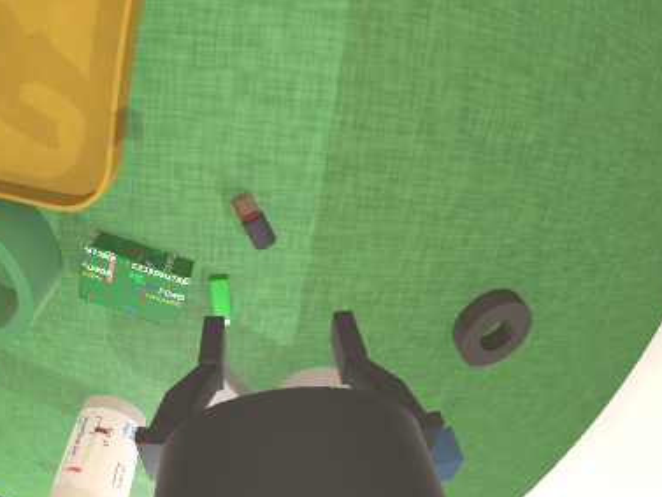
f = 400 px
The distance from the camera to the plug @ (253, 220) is 0.229 metres.
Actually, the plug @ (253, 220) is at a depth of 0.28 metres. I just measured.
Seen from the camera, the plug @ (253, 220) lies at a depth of 0.28 metres.
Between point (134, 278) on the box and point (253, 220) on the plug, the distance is 0.101 metres.
